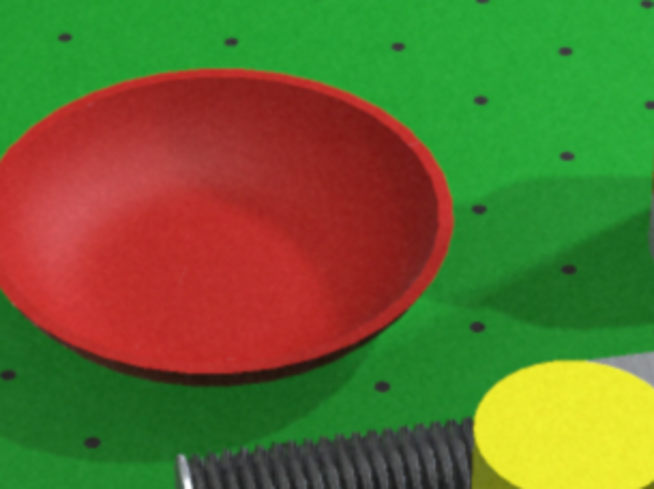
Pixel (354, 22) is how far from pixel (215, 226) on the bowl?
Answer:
3.4 inches.
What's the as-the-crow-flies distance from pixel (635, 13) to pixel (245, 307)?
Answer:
5.6 inches.
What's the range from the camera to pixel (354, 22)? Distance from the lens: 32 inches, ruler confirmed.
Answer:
32 inches.
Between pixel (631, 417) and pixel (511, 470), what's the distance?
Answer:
0.8 inches.
